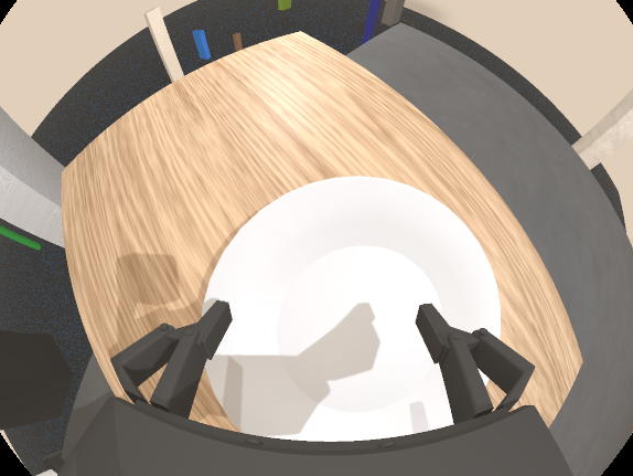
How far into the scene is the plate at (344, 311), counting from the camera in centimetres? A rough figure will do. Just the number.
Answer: 15
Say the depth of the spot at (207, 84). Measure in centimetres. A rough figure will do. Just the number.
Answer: 22
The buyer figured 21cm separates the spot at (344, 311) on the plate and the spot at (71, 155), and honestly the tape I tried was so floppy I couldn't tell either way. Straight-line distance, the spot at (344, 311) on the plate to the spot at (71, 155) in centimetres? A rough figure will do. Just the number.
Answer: 261
